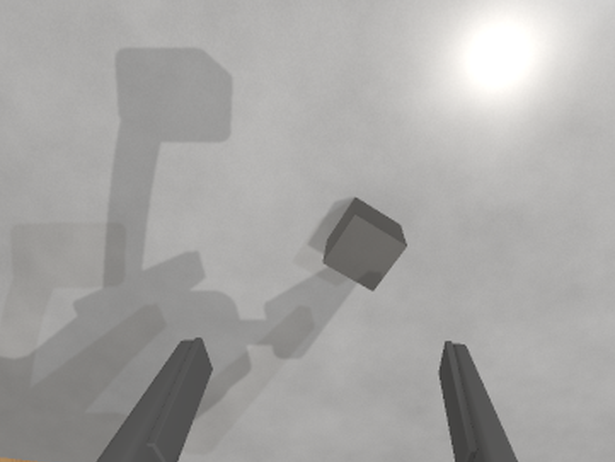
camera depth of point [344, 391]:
20.4 centimeters
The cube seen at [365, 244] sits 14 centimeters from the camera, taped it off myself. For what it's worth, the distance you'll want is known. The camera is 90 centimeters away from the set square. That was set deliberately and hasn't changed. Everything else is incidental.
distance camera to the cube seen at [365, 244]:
14 centimeters
